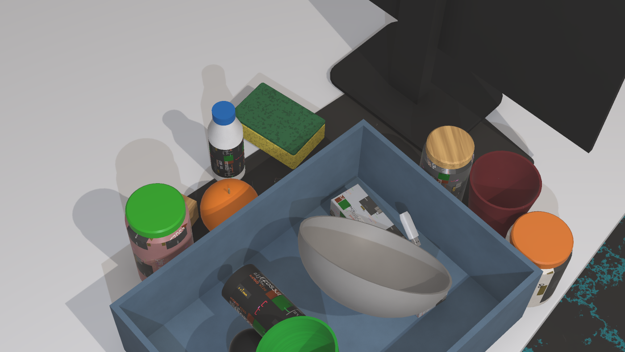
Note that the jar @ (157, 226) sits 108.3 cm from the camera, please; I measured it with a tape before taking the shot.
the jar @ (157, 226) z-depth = 108.3 cm
